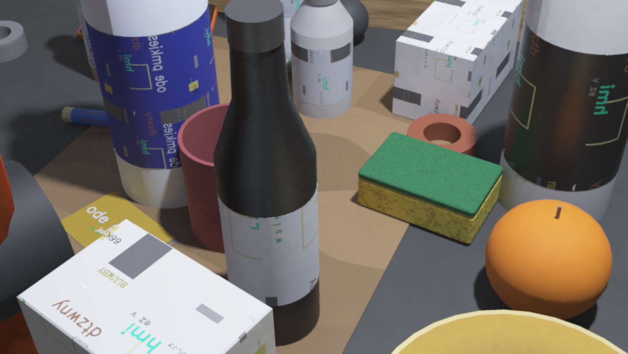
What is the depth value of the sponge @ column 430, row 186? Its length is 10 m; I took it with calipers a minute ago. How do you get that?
10 m can't be right, so I'll go by the picture.
Physical span ≈ 10.3 cm
Edges: (367, 161), (492, 207)
Span in pixels = sqrt((492 - 367)^2 + (207 - 161)^2) = 133 px
Focal length ≈ 790 px
Distance = focal length * physical span / span in pixels = 790 * 10.3 / 133 = 61.2 cm
